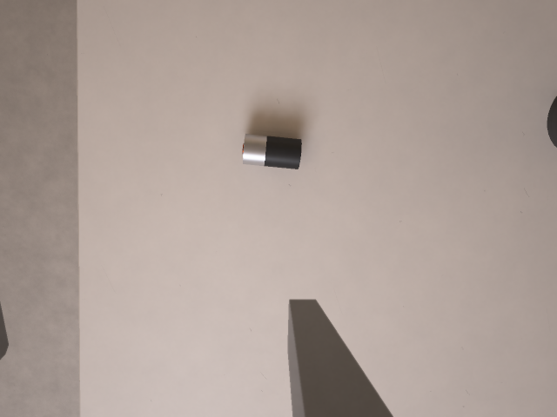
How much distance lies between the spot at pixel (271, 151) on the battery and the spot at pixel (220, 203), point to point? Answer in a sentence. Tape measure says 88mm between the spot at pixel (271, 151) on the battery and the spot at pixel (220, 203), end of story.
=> It comes to 88mm.
